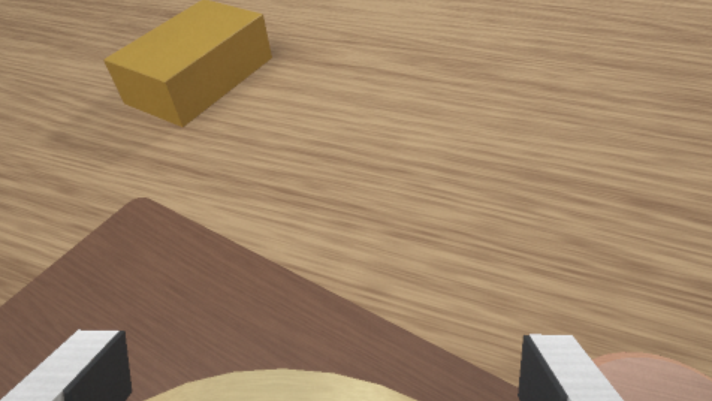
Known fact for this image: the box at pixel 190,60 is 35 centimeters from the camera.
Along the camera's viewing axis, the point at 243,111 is 37 centimeters out.
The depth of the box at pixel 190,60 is 35 centimeters.
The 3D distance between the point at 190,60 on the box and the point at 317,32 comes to 13 centimeters.
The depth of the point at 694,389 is 12 centimeters.
